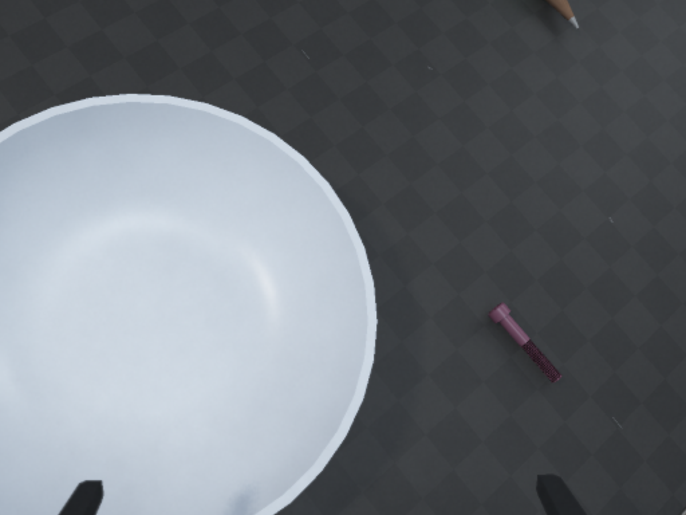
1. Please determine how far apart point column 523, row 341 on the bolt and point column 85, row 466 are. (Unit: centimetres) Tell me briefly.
Straight line: 16.1cm.
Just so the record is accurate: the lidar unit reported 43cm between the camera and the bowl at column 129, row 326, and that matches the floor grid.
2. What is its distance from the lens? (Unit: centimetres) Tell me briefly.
From what you told me, 43cm.
